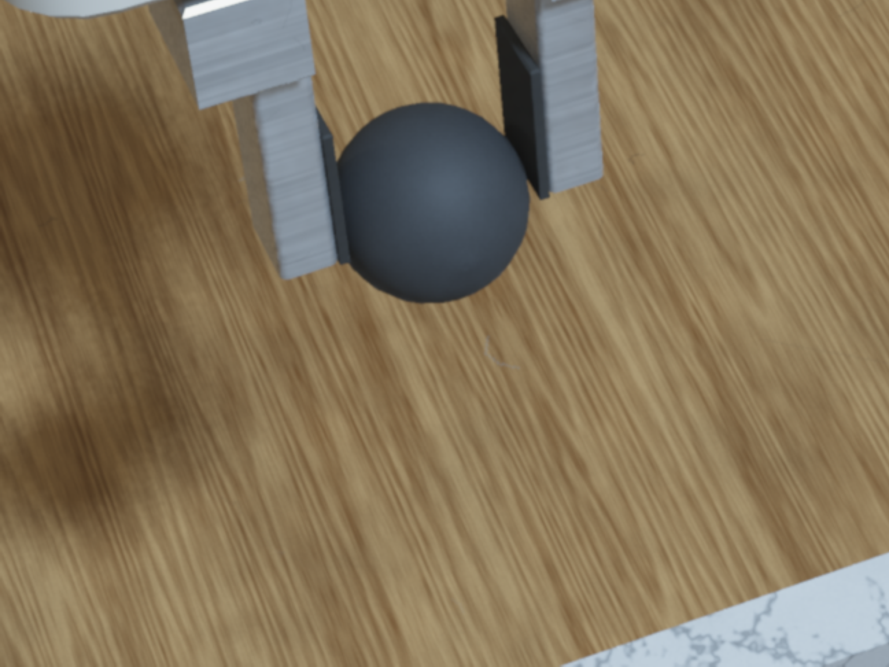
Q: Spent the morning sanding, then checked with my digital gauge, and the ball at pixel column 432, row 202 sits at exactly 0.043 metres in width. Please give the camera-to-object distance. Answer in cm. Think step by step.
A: Real size = 4.3 cm (as stated)
Endpoints: (344, 213), (528, 190)
Size in pixels = √((528 - 344)² + (213 - 190)²) = 185 px
Focal length ≈ 3030 px
Depth = focal length × real size / size in pixels = 3030 × 4.3 / 185 = 70.4 cm
